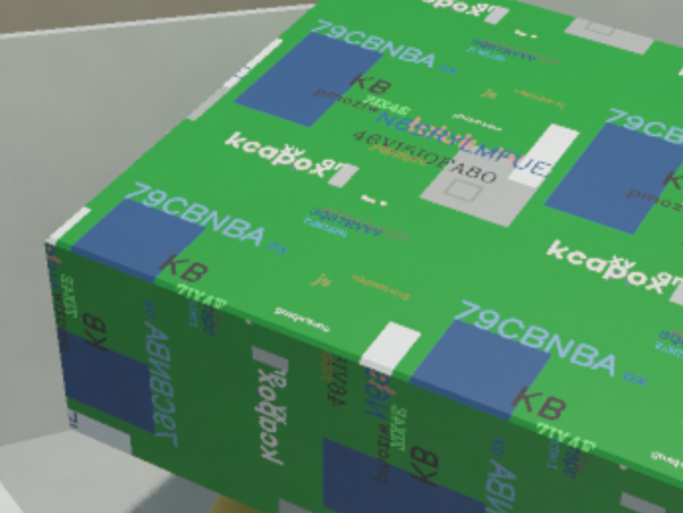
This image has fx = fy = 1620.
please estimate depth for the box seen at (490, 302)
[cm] about 28.3 cm
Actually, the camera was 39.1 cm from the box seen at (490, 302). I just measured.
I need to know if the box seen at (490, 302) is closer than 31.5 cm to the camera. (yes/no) no
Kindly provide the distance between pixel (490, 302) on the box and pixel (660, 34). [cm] about 38 cm
